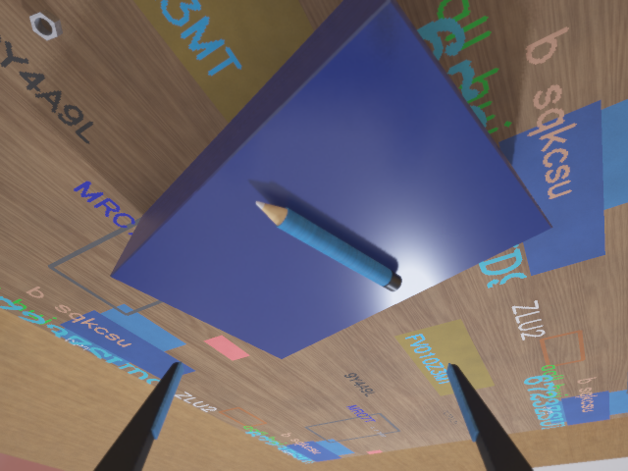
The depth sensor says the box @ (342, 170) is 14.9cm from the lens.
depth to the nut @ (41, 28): 15.9cm
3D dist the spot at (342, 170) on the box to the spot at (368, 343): 23.7cm
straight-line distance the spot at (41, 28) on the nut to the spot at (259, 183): 11.7cm
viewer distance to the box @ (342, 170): 14.9cm
